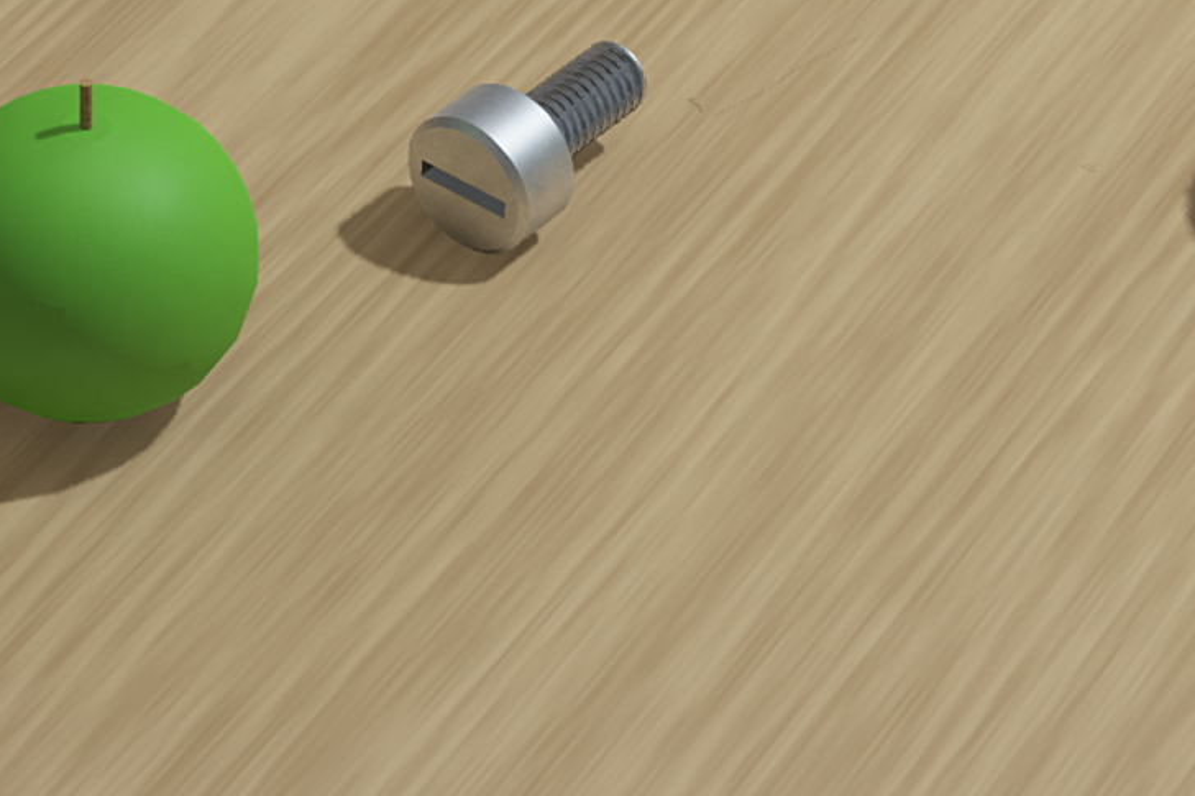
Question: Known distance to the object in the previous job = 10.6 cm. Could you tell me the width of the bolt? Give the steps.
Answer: Depth ≈ 101.6 cm
Opposite edges: (492, 84), (572, 190)
Size in the image = √((572 - 492)² + (190 - 84)²) = 133 px
Focal length ≈ 5200 px
Real size = depth · size in the image / focal length = 101.6 · 133 / 5200 = 2.6 cm
